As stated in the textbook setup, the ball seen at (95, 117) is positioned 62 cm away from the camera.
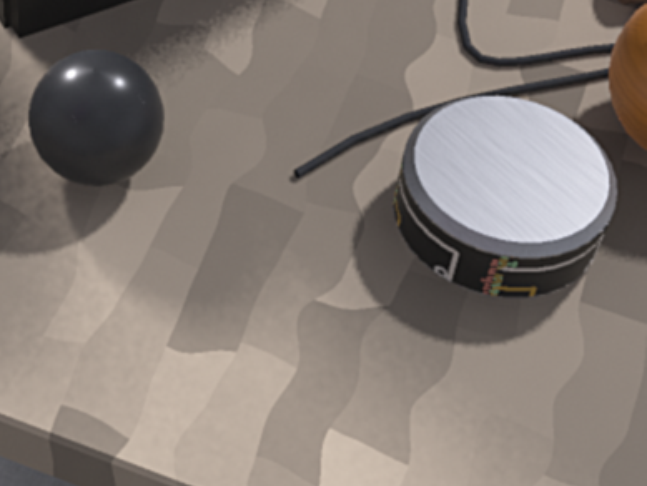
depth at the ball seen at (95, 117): 62 cm
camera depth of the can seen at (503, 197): 61 cm
